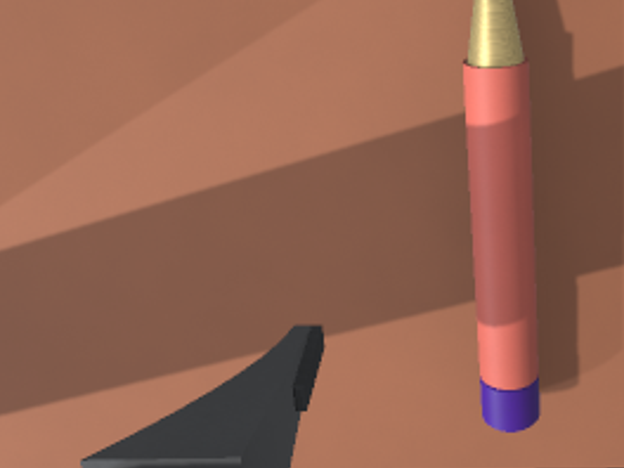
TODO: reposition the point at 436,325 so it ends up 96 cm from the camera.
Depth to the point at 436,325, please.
~25 cm.
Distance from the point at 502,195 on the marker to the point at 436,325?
~5.5 cm.
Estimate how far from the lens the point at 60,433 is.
~29.1 cm.
